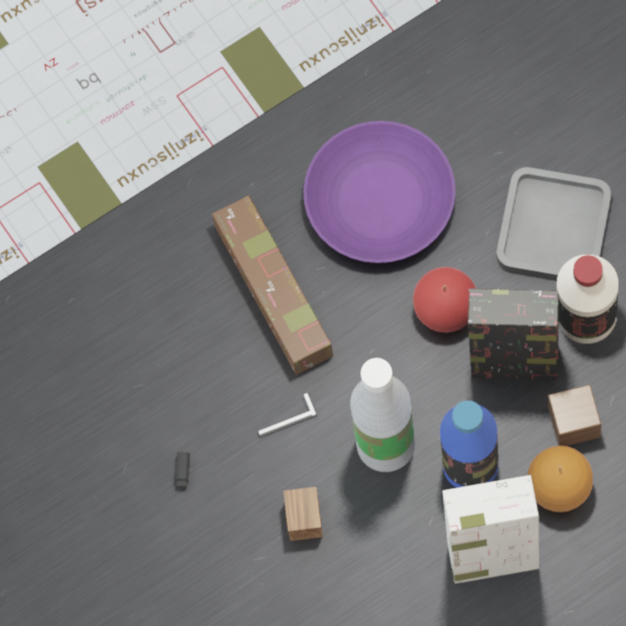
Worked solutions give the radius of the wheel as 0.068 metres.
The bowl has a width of 0.16 metres.
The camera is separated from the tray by 4.05 metres.
